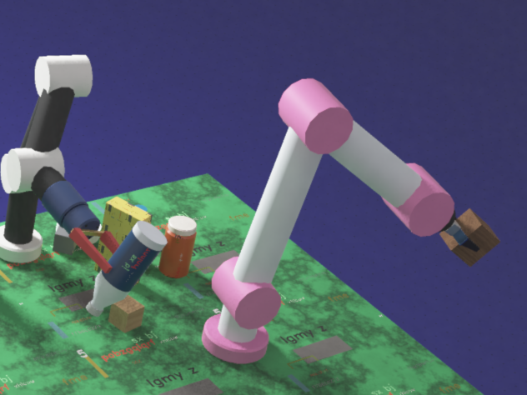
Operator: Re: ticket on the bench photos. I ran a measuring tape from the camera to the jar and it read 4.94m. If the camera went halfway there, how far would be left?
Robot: 2.47m
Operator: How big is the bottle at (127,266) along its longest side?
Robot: 0.28m
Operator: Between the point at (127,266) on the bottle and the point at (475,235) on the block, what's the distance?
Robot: 1.19m
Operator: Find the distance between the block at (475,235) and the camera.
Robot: 4.88m
